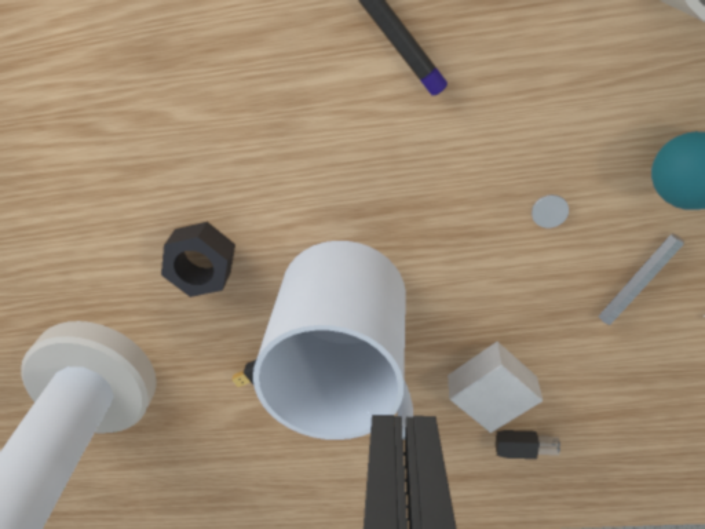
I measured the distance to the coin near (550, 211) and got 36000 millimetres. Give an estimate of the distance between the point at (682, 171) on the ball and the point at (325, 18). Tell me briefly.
Looks like 191 millimetres.
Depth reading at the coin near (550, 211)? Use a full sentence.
I think there's been a mix-up: it looks like 357 millimetres, not 36000 millimetres.
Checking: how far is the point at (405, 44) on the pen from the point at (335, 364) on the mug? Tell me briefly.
Looks like 198 millimetres.
